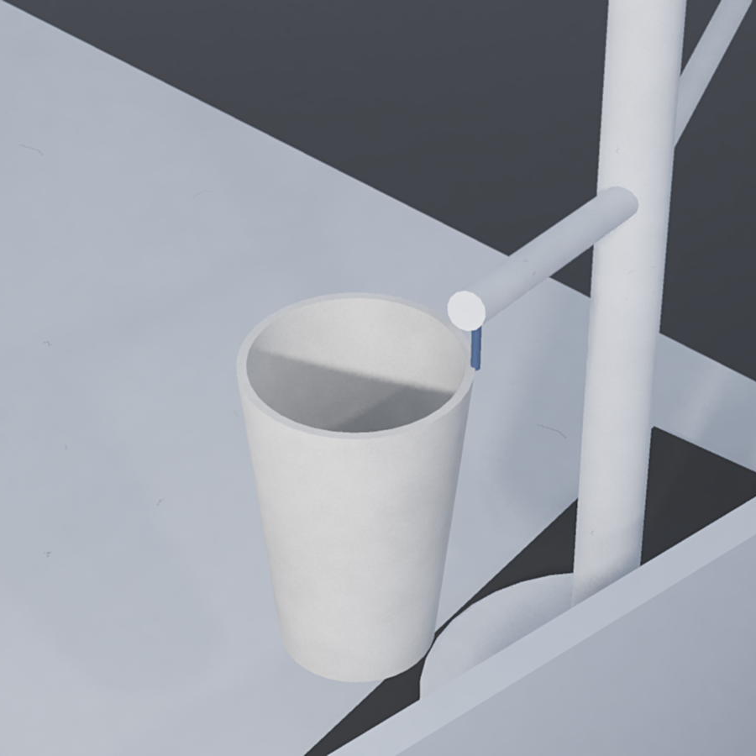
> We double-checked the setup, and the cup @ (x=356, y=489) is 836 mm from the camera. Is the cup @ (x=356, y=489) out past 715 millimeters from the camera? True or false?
true
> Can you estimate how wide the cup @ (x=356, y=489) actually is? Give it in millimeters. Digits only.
64
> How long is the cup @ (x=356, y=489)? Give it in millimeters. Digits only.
126
